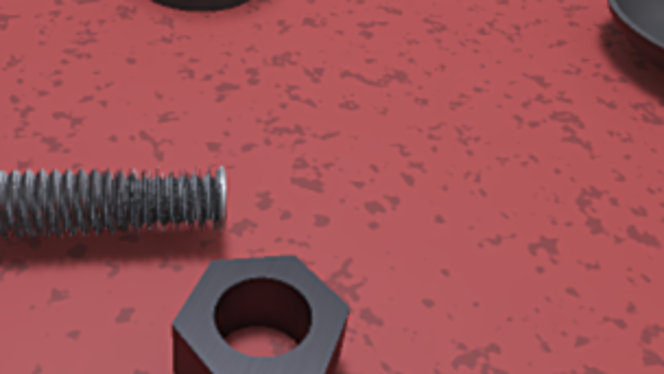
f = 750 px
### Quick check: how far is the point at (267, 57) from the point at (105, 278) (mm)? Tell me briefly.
About 132 millimetres, straight-line.

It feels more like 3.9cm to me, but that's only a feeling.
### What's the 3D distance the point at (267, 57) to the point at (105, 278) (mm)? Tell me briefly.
Straight line: 132 millimetres.

